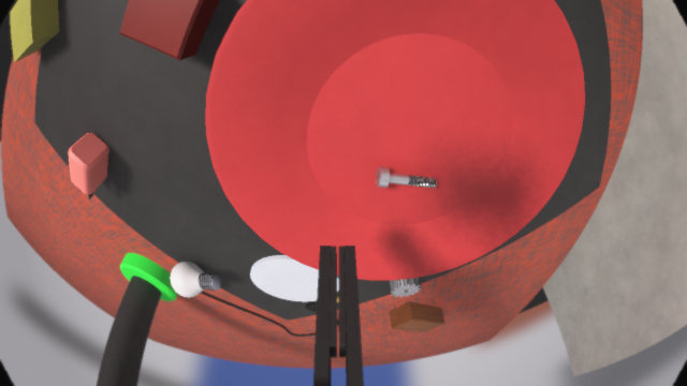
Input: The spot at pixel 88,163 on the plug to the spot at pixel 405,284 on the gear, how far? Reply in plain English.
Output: Around 27.6 cm, point to point.
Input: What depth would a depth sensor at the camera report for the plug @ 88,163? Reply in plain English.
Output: Around 9.2 cm.
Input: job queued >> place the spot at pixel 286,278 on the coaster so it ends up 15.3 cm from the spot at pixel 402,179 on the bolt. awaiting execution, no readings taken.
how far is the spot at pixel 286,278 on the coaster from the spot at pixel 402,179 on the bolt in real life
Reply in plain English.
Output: It's about 14.7 cm.
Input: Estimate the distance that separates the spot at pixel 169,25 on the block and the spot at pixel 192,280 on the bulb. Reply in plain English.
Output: It's about 20.5 cm.
